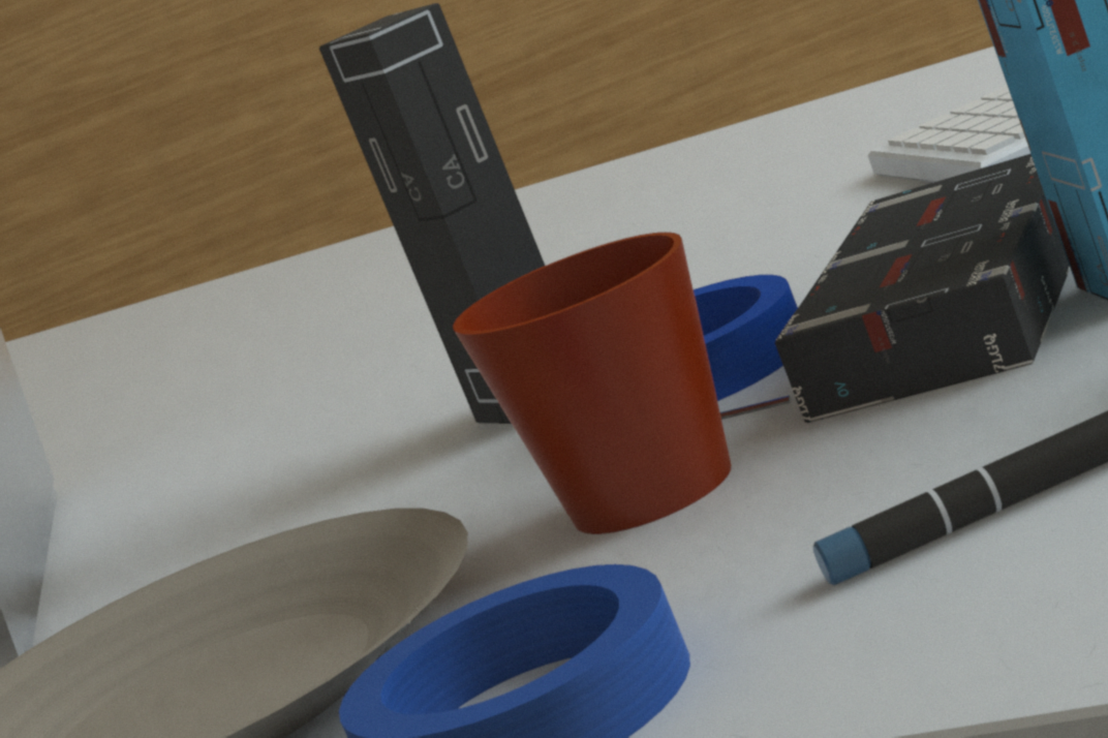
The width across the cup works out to 7 cm.
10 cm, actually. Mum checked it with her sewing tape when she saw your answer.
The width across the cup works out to 10 cm.
